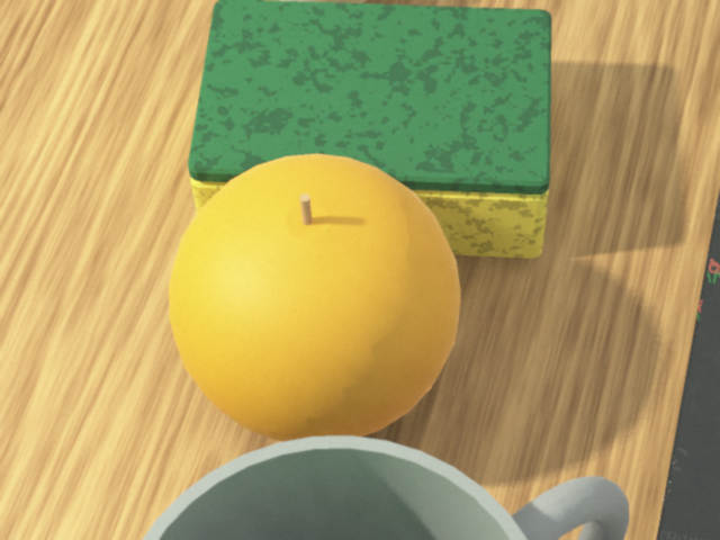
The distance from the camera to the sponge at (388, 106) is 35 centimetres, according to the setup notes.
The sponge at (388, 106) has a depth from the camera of 35 centimetres.
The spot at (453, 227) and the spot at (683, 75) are 7.7 centimetres apart.
